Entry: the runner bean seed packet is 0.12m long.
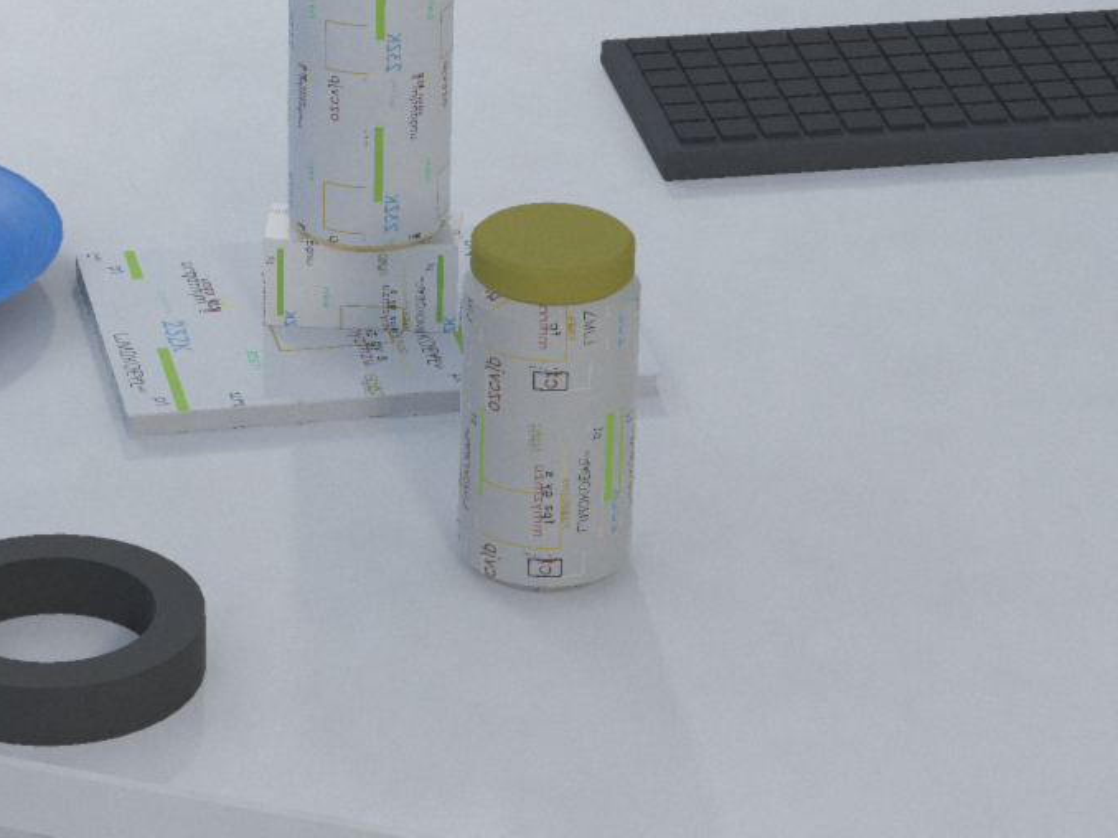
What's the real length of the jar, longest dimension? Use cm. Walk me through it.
Distance from the camera ~ 185.9 cm
Edge pixels: (545, 591), (553, 204)
Apparent span = sqrt((553 - 545)**2 + (591 - 204)**2) = 387 px
Focal length ~ 5010 px
Real span = distance from the camera * apparent span / focal length = 185.9 * 387 / 5010 = 14.4 cm
